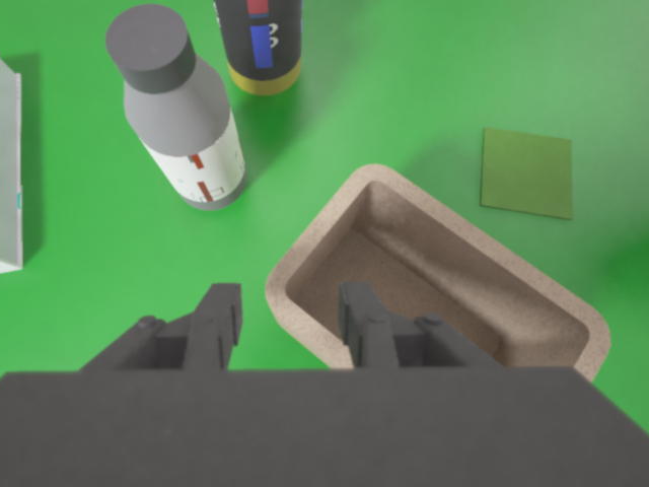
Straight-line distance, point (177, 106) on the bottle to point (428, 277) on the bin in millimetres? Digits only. 159
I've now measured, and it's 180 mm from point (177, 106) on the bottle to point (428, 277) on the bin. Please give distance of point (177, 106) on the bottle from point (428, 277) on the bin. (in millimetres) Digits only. 180
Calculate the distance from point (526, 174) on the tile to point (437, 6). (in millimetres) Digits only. 163
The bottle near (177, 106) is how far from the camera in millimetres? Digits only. 175
